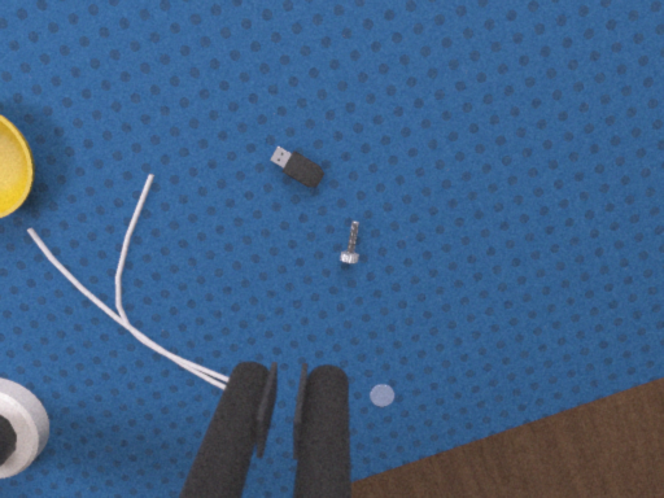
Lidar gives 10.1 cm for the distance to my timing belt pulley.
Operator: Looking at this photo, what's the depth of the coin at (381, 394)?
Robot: ~42.4 cm
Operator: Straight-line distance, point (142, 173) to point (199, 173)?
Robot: ~4.5 cm
